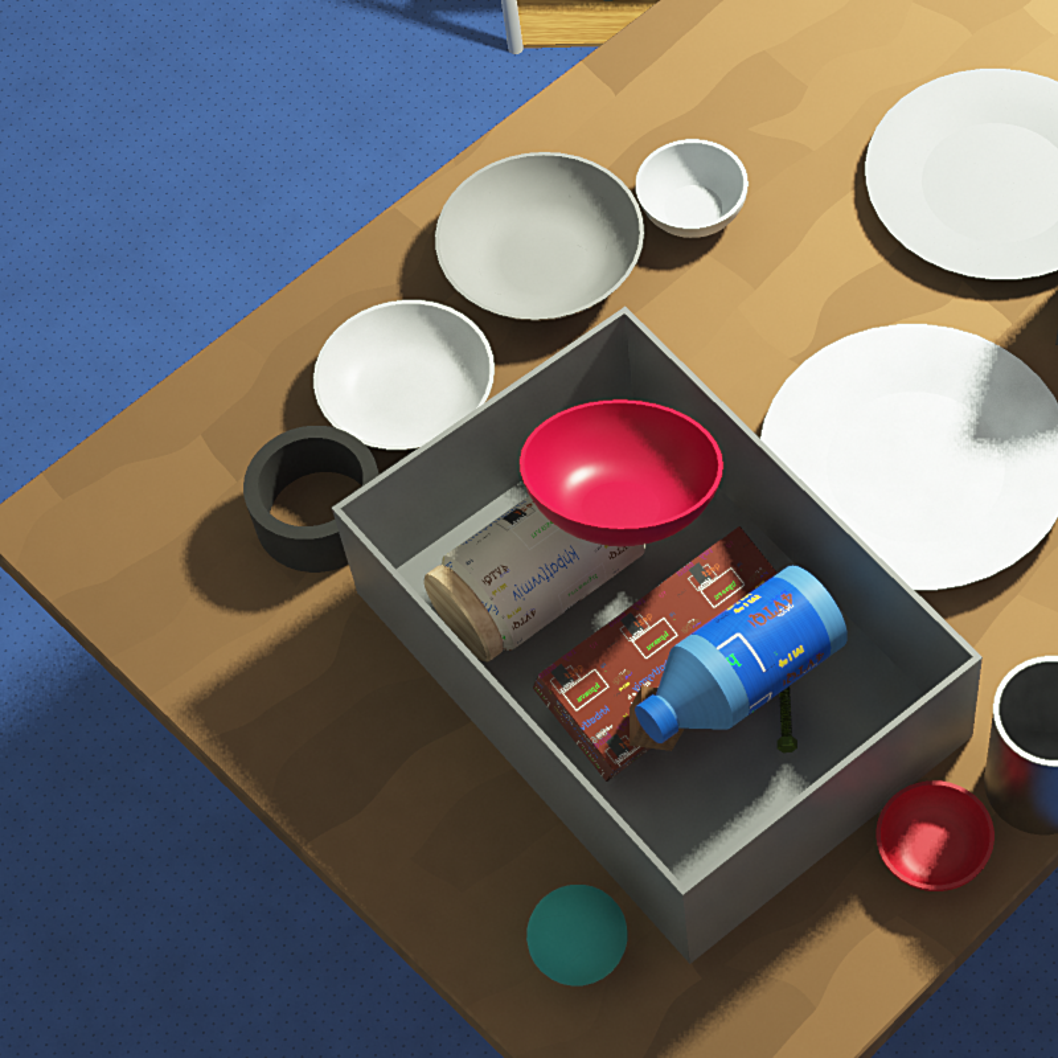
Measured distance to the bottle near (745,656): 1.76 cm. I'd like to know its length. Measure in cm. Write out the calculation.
1.76 cm can't be right, so I'll go by the picture.
Depth ≈ 176.1 cm
Endpoints: (643, 728), (830, 596)
Apparent size = sqrt((830 - 643)^2 + (728 - 596)^2) = 229 px
Focal length ≈ 2630 px
Actual size = depth * apparent size / focal length = 176.1 * 229 / 2630 = 15.3 cm
